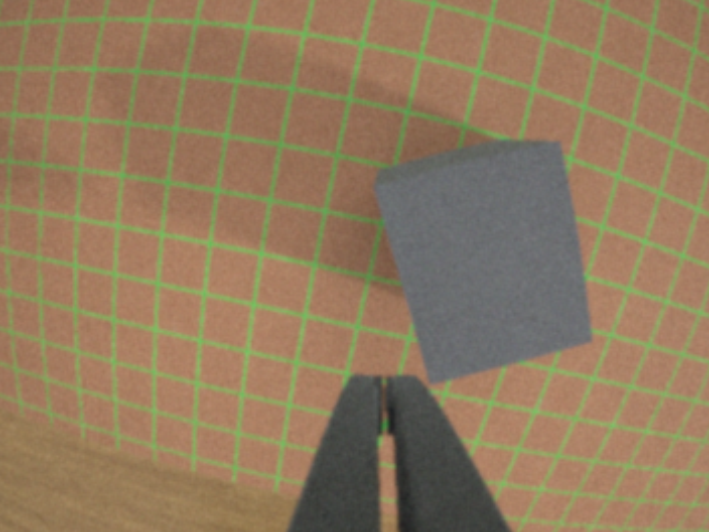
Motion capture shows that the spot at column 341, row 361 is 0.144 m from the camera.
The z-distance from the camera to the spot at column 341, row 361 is 0.144 m.
